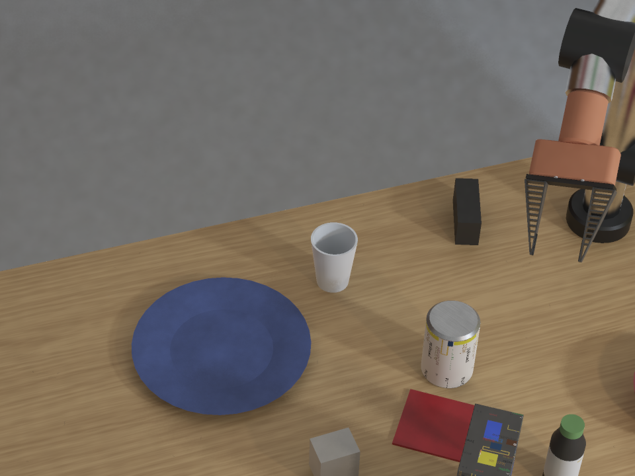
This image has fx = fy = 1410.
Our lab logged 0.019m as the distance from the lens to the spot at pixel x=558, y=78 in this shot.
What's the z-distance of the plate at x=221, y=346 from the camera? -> 2.01m
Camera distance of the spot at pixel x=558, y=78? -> I think there's been a mix-up: it looks like 3.6m, not 0.019m.
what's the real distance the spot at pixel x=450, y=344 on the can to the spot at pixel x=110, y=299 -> 0.52m
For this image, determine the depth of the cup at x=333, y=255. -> 2.03m
